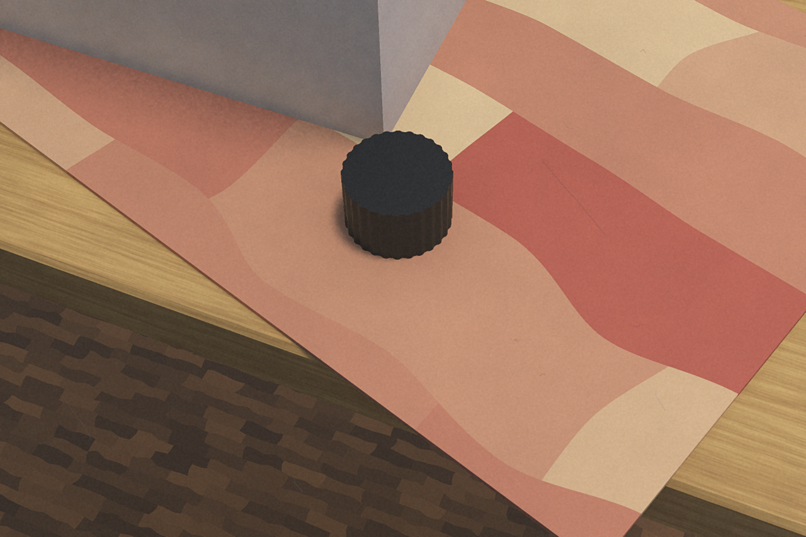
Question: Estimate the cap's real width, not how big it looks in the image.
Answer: 35 millimetres

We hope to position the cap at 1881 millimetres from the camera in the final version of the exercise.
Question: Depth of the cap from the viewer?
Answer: 407 millimetres

